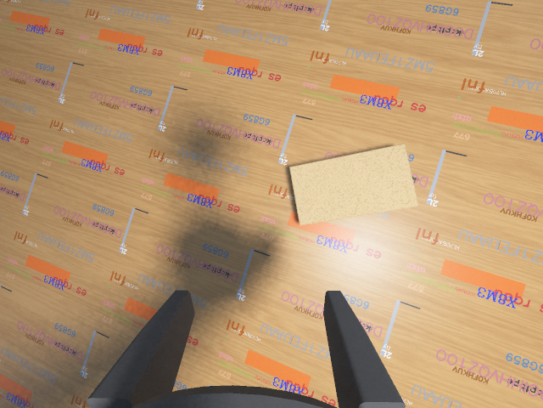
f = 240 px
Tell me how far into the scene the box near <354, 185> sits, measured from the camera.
It's roughly 9.6 inches from the lens.
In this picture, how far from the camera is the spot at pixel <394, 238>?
Approximately 10.1 inches.
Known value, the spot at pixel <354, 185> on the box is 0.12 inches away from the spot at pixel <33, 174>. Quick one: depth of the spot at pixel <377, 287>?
The depth is 10.1 inches.
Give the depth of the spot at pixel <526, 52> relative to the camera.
Close to 9.7 inches.
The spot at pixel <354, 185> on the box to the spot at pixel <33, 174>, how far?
0.12 inches can't be right. It looks like about 17.1 inches.
